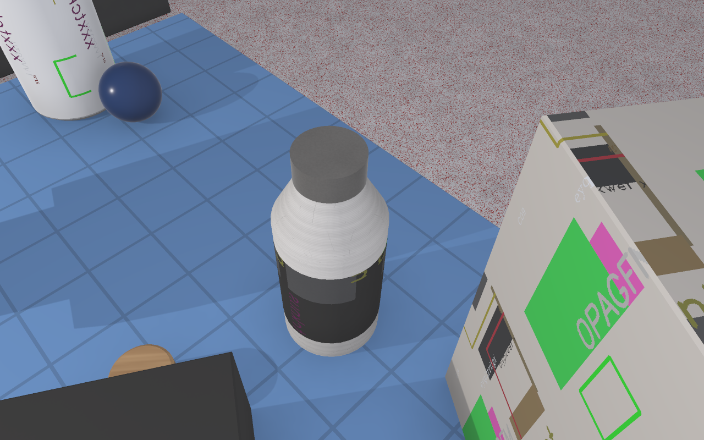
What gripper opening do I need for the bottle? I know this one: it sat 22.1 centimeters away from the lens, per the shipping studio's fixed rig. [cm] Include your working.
Distance from the camera = 22.1 cm (from the question)
Edge pixels: (273, 235), (386, 247)
Size in the image = sqrt((386 - 273)^2 + (247 - 235)^2) = 114 px
Focal length ≈ 530 px
Real size = distance from the camera * size in the image / focal length = 22.1 * 114 / 530 = 4.8 cm
